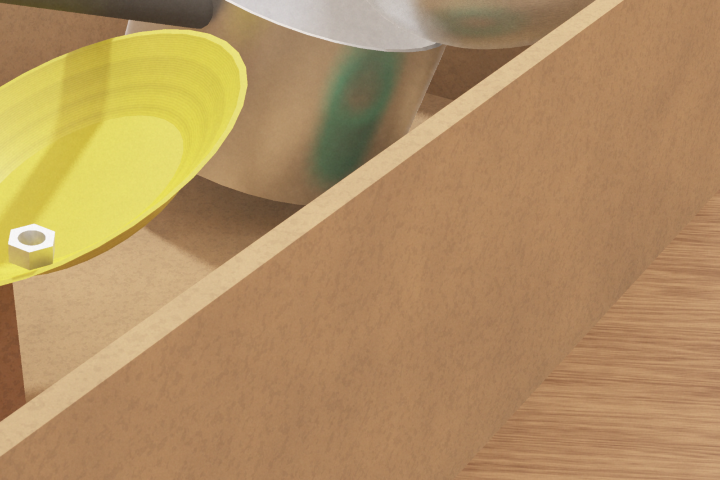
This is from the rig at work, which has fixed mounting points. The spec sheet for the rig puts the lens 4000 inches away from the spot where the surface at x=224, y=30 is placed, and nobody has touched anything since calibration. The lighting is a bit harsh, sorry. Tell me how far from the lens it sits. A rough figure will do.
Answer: It looks closer to 30 inches, so I'd double-check that 4000 inches.
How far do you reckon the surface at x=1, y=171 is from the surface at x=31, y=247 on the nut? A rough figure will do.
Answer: 5 inches.
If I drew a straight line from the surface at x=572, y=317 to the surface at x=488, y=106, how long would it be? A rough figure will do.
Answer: 7 inches.
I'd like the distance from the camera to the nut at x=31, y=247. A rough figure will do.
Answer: 22 inches.
